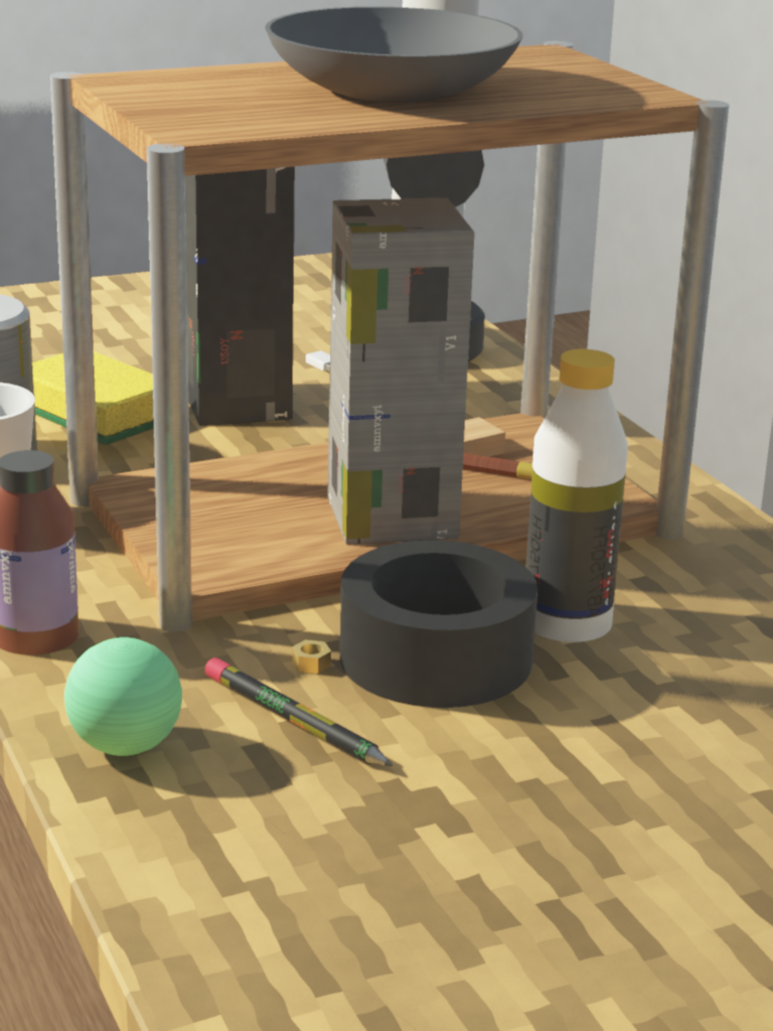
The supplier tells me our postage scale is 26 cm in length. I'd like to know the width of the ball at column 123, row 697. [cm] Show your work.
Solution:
Depth ≈ 95.2 cm
Edge pixels: (64, 697), (181, 697)
Apparent size = 181 − 64 = 117 px
Focal length ≈ 1880 px
Real size = depth × apparent size / focal length = 95.2 × 117 / 1880 = 5.9 cm
